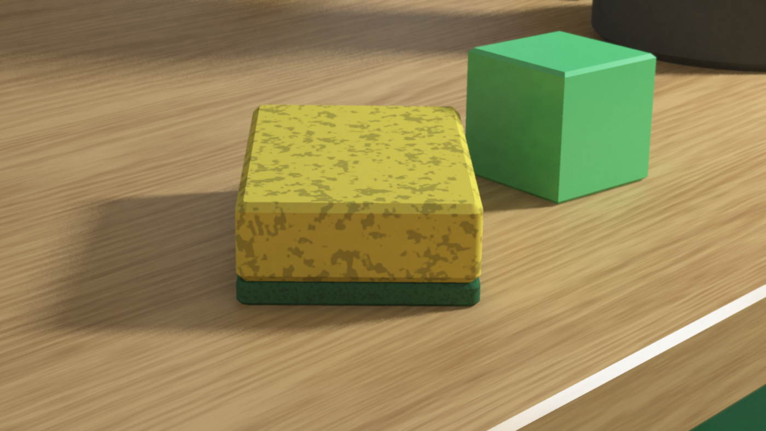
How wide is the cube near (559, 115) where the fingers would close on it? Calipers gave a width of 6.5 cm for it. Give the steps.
Actual size: about 6.5 cm (from the question)
No estimate is needed, so the answer is 6.5 cm.
